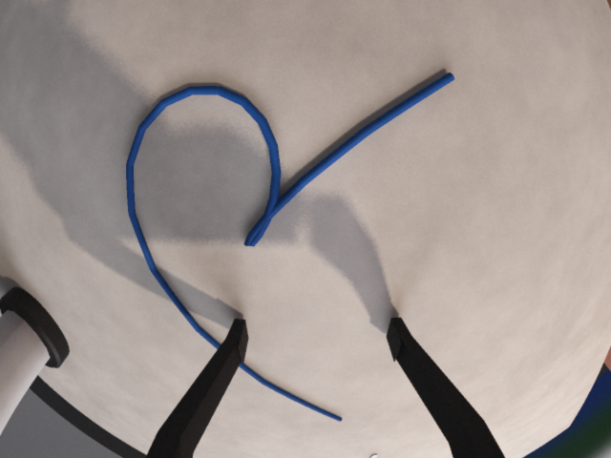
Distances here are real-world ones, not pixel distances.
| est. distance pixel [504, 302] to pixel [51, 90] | 12.4 inches |
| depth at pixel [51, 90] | 3.7 inches |
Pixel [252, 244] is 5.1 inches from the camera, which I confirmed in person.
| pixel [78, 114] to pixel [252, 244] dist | 4.7 inches |
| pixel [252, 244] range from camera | 5.1 inches |
